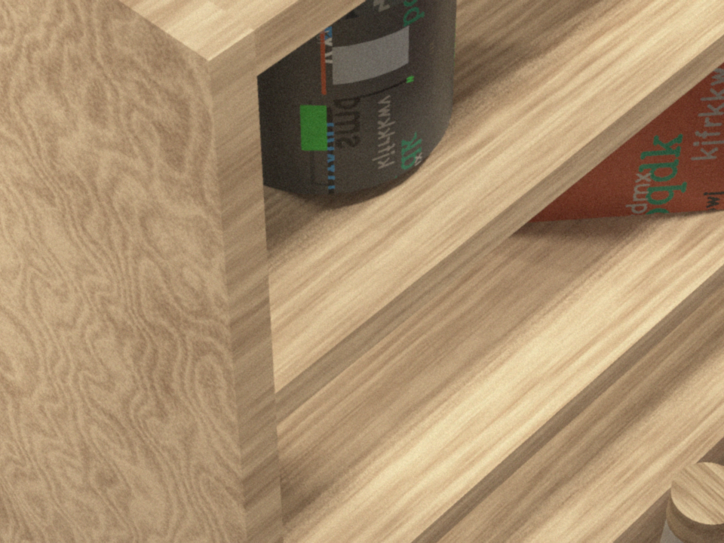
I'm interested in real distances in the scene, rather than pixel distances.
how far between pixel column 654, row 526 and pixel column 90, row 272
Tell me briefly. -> Estimated: 0.535 metres.
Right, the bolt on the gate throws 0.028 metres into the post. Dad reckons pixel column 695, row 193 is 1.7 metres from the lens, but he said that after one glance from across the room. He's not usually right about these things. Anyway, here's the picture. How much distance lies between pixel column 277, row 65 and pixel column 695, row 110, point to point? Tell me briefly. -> 0.242 metres
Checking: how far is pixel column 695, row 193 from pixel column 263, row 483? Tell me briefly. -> ~0.279 metres
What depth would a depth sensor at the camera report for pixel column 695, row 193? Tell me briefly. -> Pixel column 695, row 193 sits about 0.826 metres away.
